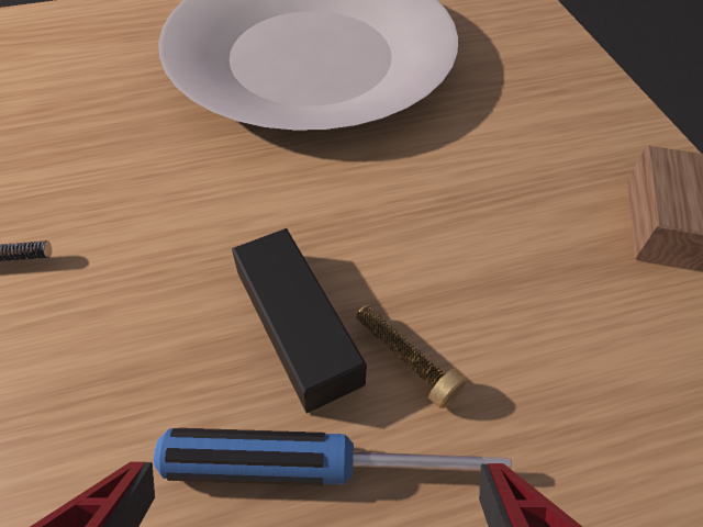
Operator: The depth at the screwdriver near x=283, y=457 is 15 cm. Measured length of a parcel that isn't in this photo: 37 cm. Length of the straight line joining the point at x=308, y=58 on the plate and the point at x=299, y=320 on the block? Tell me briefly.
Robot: Straight line: 15.2 cm.
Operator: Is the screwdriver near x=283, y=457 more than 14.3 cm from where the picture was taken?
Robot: yep
